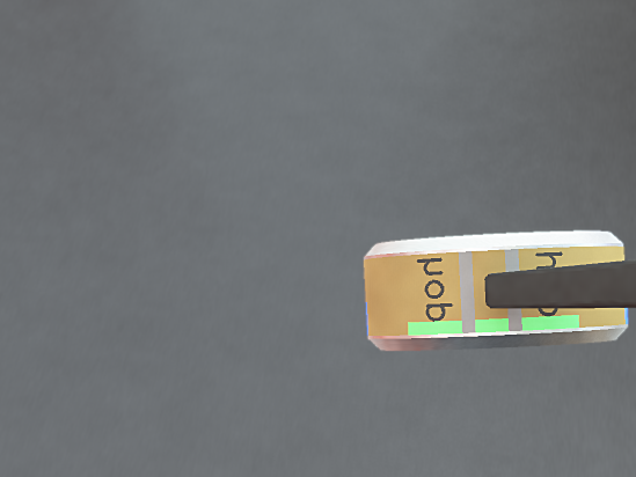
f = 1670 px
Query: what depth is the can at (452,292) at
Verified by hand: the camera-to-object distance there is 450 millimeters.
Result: 450 millimeters
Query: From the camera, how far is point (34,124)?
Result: 1983 millimeters
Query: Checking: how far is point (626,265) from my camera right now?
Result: 419 millimeters
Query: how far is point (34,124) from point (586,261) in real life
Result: 1590 millimeters
